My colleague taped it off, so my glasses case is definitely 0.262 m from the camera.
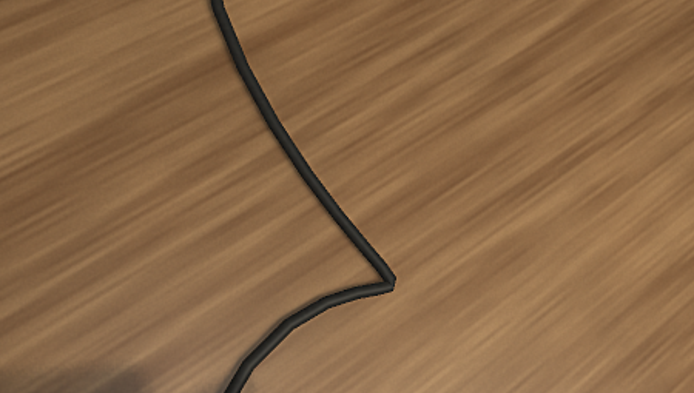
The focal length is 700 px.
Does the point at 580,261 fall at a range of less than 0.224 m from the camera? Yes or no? No
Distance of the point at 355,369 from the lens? Its depth is about 0.244 m.
